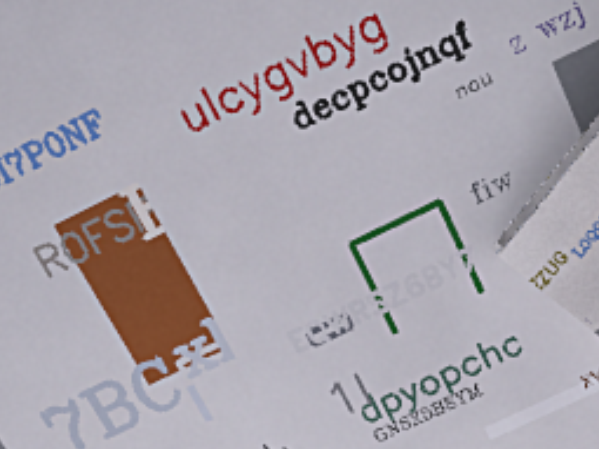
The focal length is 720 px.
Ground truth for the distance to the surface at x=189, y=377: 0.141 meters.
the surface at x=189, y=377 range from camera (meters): 0.141
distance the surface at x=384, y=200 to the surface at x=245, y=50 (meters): 0.036
